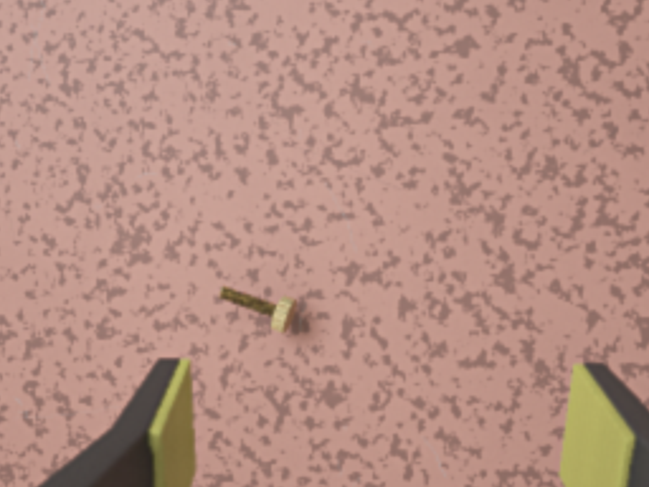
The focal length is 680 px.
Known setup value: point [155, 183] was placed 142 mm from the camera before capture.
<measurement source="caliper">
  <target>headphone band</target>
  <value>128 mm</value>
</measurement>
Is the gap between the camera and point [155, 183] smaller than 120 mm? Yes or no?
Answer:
no
